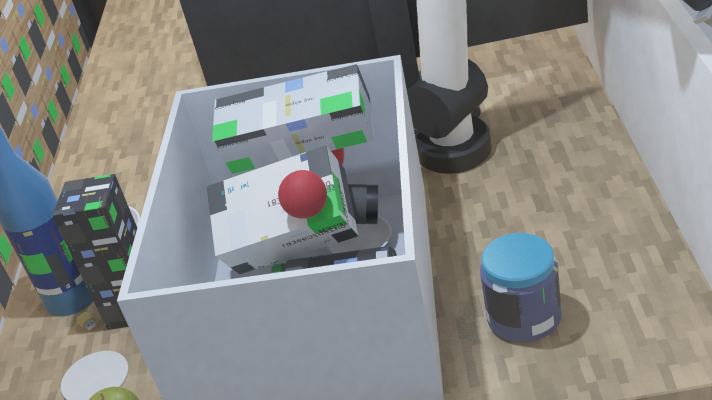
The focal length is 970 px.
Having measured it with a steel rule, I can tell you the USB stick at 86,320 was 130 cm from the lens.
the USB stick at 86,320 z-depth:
130 cm
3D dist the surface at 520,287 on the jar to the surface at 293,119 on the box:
34.7 cm
